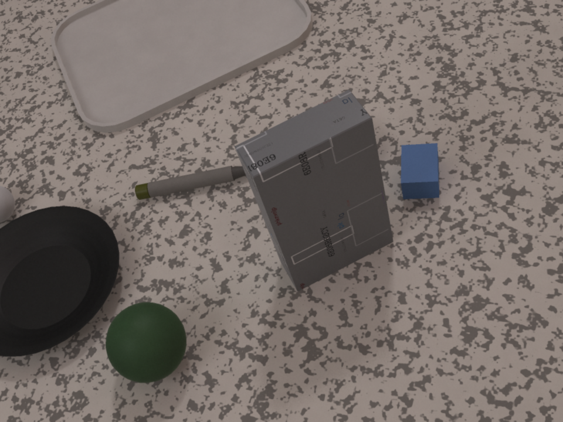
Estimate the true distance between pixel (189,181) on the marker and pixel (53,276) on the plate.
about 16 cm
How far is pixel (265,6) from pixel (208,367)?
about 45.9 cm
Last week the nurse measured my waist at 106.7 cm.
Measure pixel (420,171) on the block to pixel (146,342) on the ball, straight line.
about 28.5 cm
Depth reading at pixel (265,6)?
about 91.3 cm
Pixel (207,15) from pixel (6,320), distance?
about 43.1 cm
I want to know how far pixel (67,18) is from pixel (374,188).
about 54.1 cm
